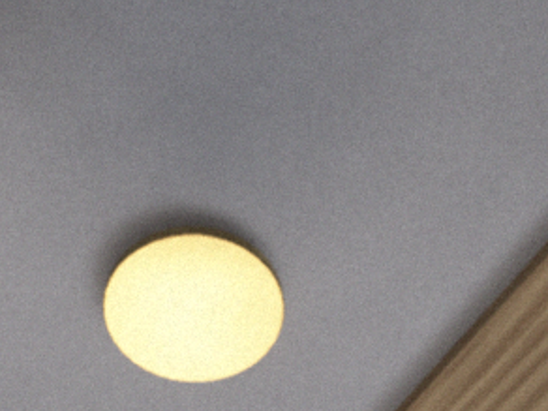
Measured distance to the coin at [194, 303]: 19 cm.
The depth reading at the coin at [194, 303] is 19 cm.
